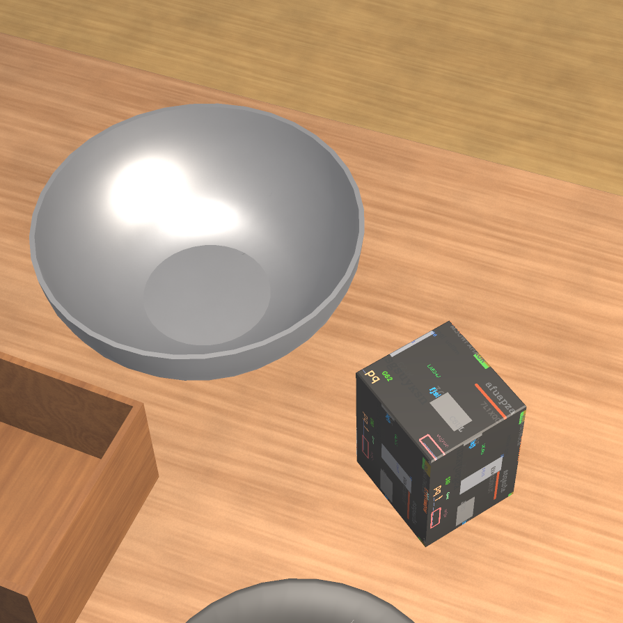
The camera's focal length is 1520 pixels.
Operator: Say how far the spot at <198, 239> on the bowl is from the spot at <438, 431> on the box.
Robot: around 10 inches
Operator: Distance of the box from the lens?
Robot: around 29.8 inches
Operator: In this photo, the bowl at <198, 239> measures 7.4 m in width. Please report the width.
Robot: About 7.4 inches, going by the photo. Is 7.4 m a typo?
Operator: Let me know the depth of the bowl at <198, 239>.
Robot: around 37.1 inches
